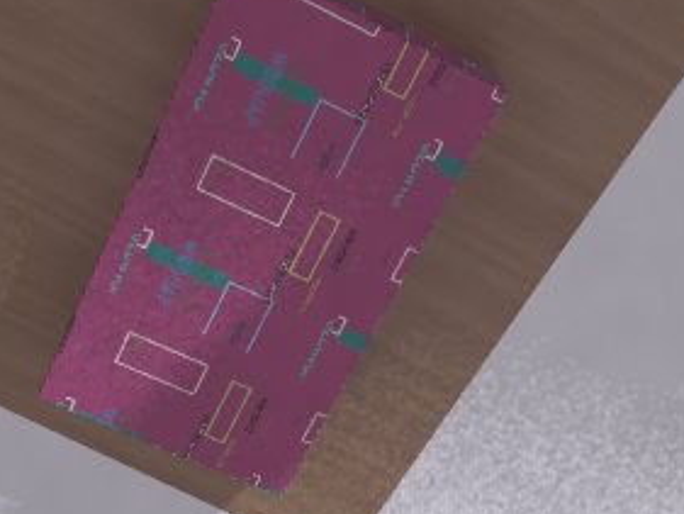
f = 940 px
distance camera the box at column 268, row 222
around 326 mm
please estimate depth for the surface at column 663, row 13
around 324 mm
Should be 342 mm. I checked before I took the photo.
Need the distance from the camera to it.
342 mm
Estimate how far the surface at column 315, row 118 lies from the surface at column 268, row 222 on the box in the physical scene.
around 43 mm
